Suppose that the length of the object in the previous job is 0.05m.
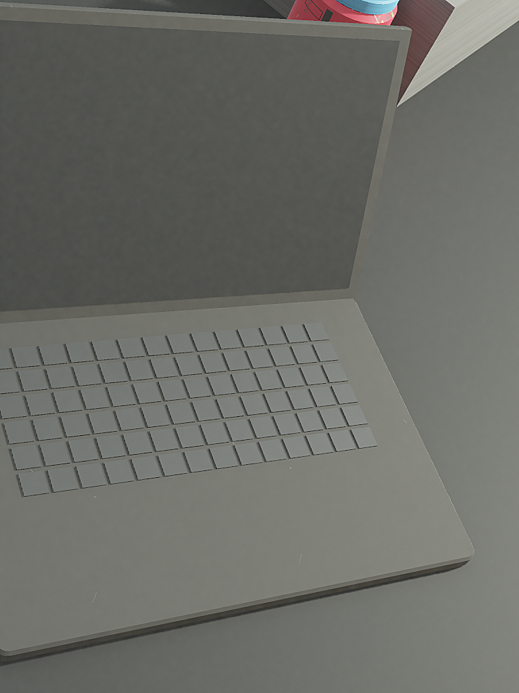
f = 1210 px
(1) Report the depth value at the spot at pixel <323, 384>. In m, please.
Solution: 0.89
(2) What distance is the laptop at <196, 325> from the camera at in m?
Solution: 0.88
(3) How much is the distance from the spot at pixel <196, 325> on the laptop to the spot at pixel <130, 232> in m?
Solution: 0.09
